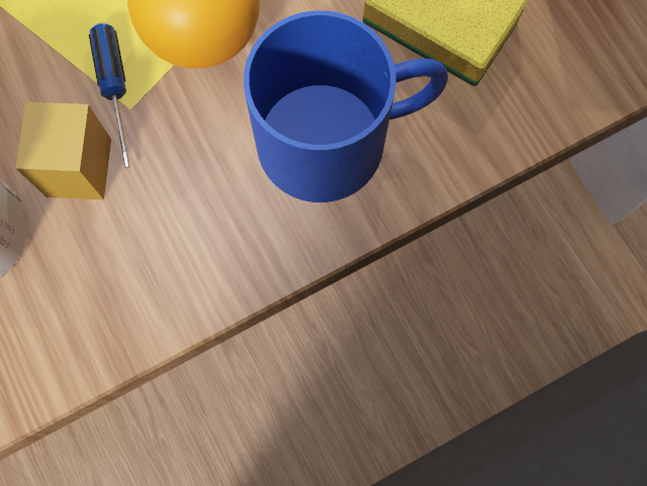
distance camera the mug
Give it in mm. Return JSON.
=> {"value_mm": 515}
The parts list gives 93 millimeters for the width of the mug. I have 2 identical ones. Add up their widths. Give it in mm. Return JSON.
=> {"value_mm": 186}
